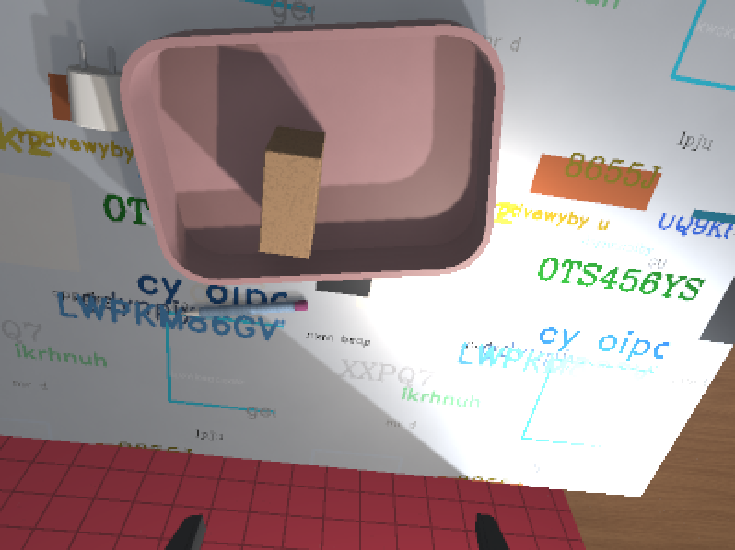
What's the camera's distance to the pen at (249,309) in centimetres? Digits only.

49

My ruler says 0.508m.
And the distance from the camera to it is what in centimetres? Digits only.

50.8

